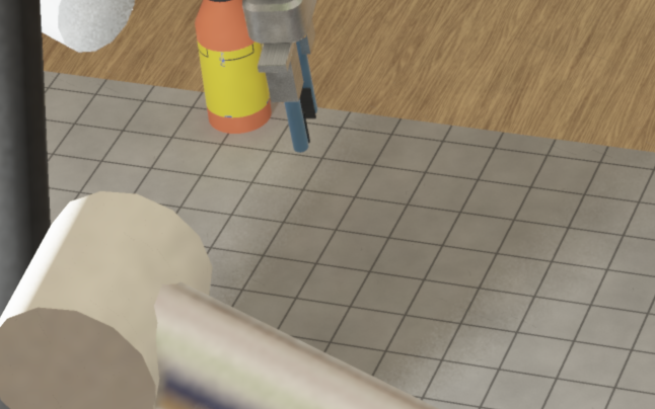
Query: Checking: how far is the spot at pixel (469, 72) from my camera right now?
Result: The depth is 12.3 feet.
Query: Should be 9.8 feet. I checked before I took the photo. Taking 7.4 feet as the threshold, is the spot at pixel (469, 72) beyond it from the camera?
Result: yes
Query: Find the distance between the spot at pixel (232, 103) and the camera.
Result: That's 6.3 feet.
